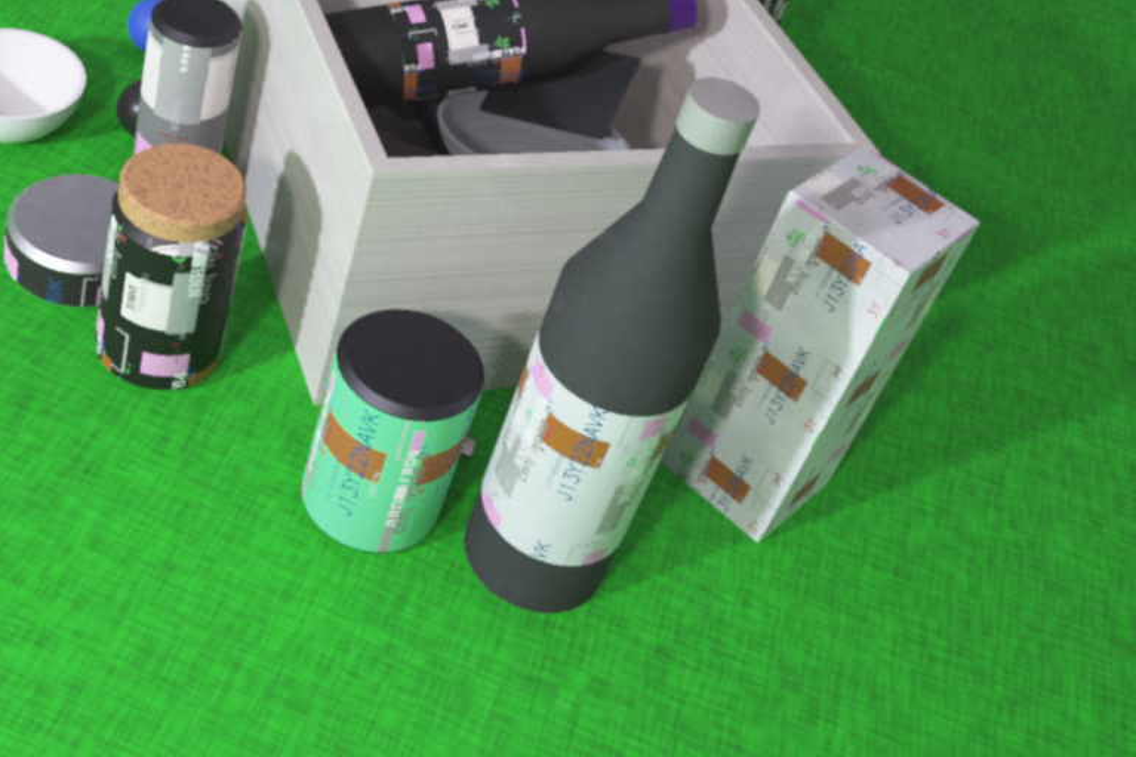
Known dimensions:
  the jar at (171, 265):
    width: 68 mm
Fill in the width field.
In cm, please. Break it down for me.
Actual size ≈ 6.8 cm (given)
No estimate is needed, so the answer is 6.8 cm.
